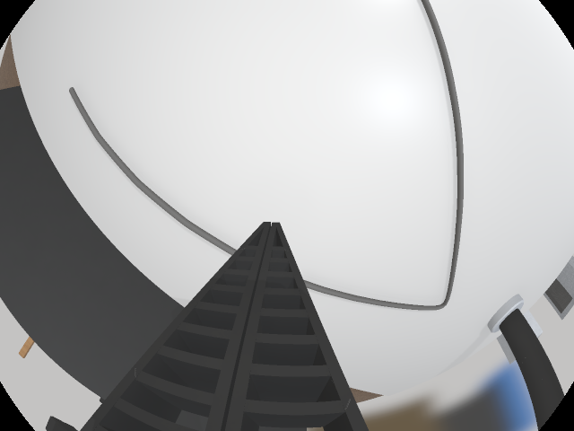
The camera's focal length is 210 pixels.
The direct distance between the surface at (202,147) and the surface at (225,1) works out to 97 millimeters.
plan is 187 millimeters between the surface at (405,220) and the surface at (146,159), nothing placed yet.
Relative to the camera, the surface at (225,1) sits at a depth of 71 millimeters.
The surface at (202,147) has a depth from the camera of 115 millimeters.
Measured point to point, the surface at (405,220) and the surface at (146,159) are 189 millimeters apart.
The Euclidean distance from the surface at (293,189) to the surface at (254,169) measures 27 millimeters.
